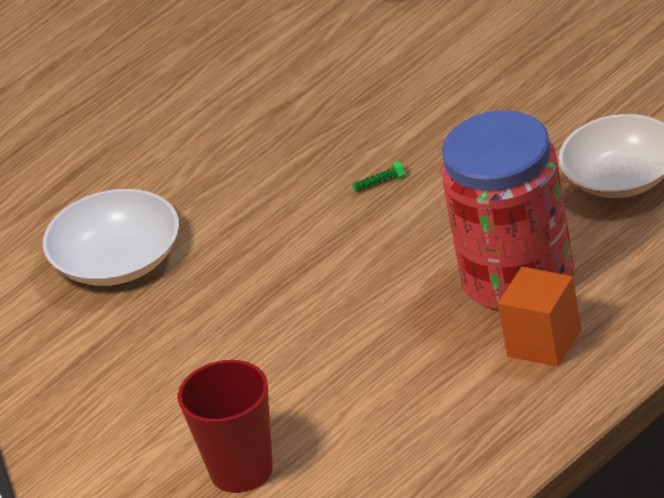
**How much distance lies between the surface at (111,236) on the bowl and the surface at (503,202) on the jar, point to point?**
1.2 ft

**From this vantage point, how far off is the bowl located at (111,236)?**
11.6 ft

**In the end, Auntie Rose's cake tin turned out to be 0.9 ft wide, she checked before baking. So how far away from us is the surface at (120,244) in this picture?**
11.6 ft

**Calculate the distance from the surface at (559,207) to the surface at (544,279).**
0.2 ft

